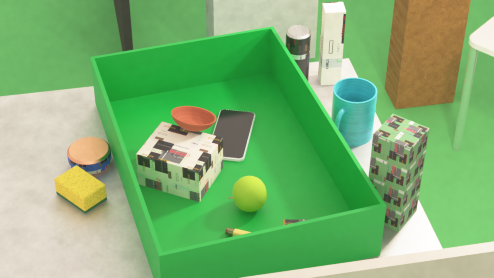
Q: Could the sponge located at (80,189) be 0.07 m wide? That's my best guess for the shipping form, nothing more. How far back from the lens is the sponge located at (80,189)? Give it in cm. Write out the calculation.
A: Real size ≈ 6.5 cm
Edges: (70, 203), (90, 174)
Apparent size = √((90 - 70)² + (203 - 174)²) = 35 px
Focal length ≈ 980 px
Distance = focal length × real size / apparent size = 980 × 6.5 / 35 = 182.0 cm
